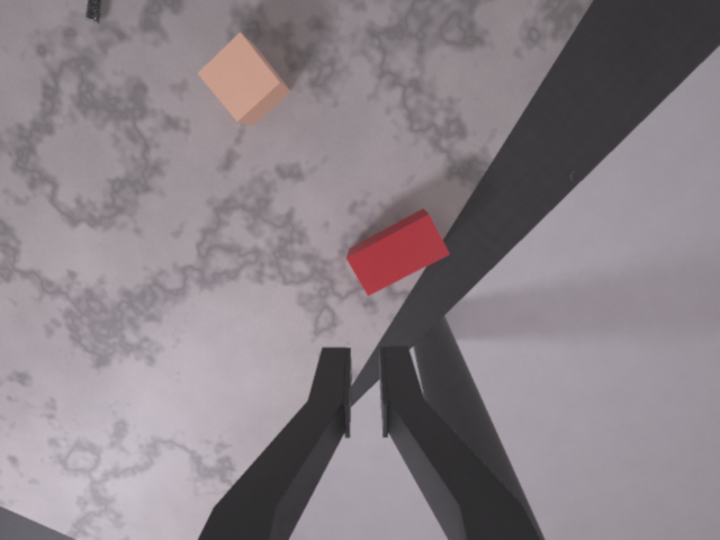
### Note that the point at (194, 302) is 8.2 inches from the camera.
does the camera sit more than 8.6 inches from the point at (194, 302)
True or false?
false

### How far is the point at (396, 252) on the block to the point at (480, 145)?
2.4 inches

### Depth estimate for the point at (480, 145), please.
7.3 inches

